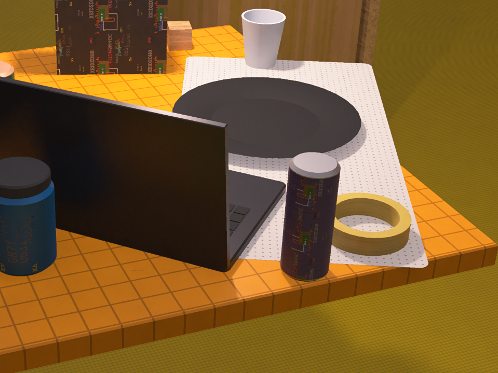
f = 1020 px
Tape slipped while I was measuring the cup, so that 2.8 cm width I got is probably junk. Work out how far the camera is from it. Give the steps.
Real size ≈ 5.7 cm
Endpoints: (243, 38), (280, 38)
Apparent size = 280 - 243 = 37 px
Distance = focal length * real size / apparent size = 1020 * 5.7 / 37 = 157.1 cm
